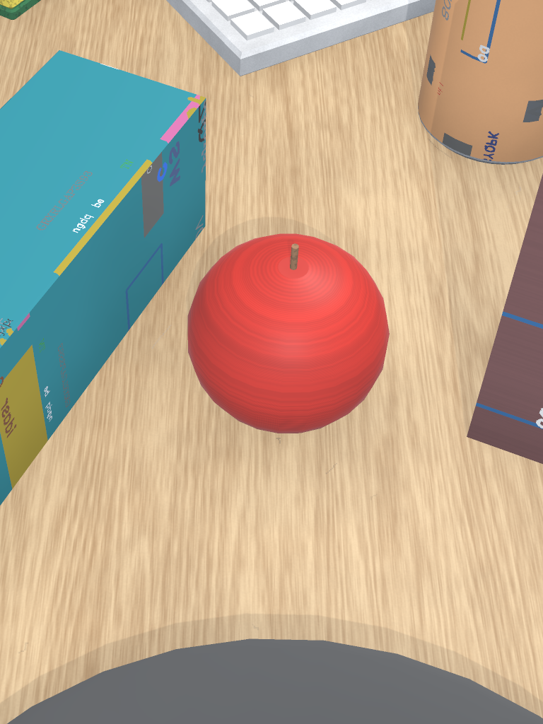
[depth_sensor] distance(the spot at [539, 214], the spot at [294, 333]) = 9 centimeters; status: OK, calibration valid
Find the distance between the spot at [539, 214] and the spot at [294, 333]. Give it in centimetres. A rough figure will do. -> 9 centimeters.
